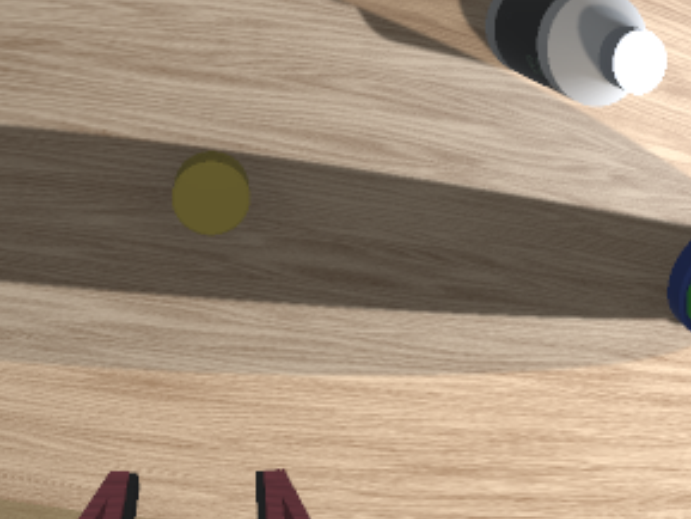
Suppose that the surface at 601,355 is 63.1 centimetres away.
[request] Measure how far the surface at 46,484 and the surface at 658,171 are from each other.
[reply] 63.9 centimetres
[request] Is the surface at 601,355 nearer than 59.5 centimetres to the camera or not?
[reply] No
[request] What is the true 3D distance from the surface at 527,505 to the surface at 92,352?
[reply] 48.8 centimetres
